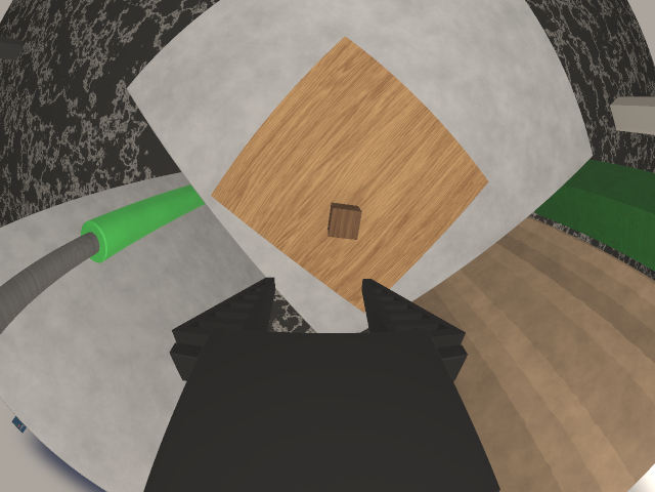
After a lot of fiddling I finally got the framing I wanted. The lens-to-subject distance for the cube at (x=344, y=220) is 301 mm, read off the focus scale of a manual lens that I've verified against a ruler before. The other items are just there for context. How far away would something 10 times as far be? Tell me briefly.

That comes to 3010 mm.

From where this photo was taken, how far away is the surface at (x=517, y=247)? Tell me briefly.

Depth: 637 mm.

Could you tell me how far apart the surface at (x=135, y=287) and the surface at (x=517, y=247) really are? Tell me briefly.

I get 1008 mm.

